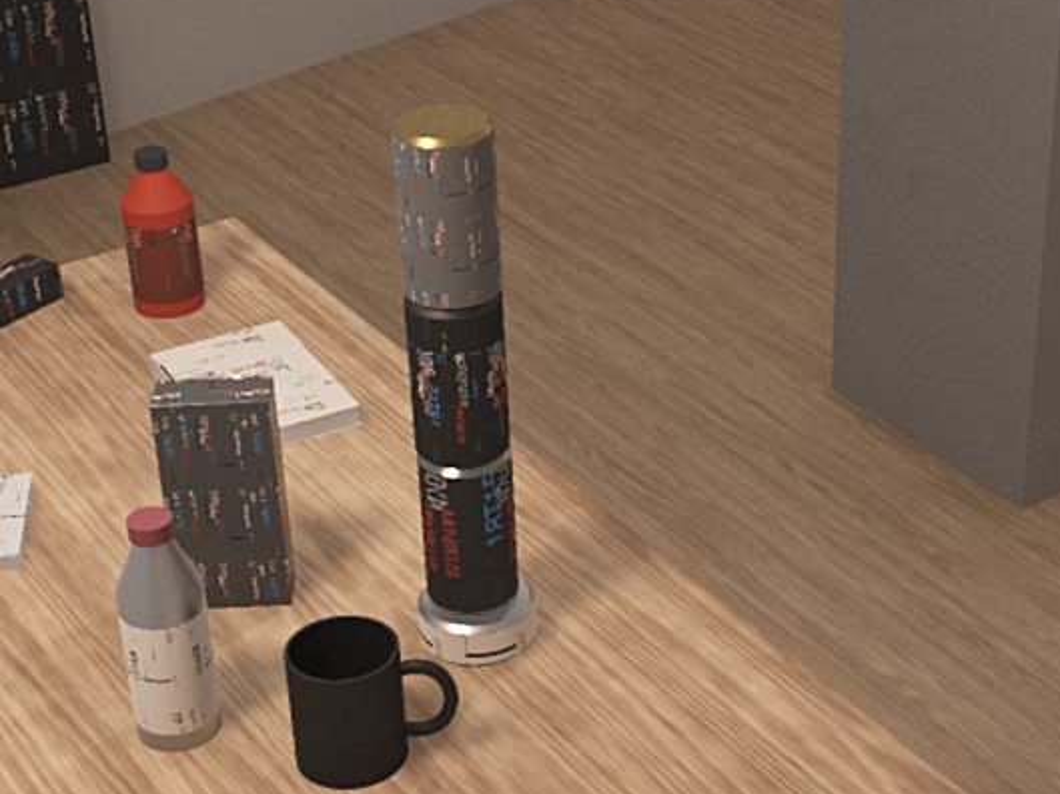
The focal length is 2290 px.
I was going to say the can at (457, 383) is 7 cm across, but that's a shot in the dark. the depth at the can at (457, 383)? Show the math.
Actual size: about 6.3 cm
Edge pixels: (411, 383), (506, 378)
Apparent size = sqrt((506 - 411)^2 + (383 - 378)^2) = 95 px
Distance from the camera = focal length * actual size / apparent size = 2290 * 6.3 / 95 = 151.9 cm
